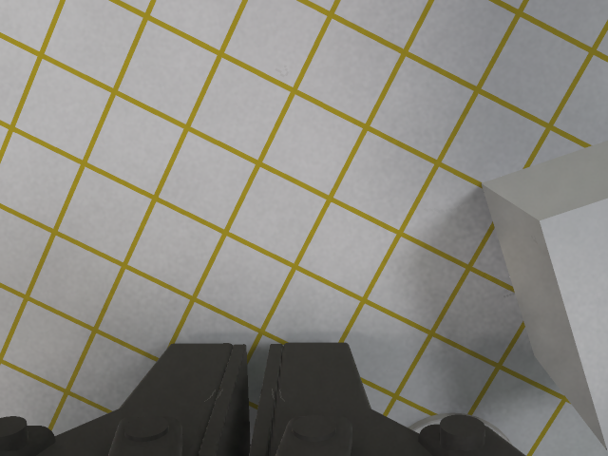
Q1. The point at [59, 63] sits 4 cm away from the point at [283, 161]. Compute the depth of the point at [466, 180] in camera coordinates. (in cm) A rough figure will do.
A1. 12 cm

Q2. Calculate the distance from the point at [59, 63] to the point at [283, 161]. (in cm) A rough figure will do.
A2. 4 cm

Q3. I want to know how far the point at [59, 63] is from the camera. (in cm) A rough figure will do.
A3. 11 cm

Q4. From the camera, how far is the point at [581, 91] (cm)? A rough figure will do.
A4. 11 cm

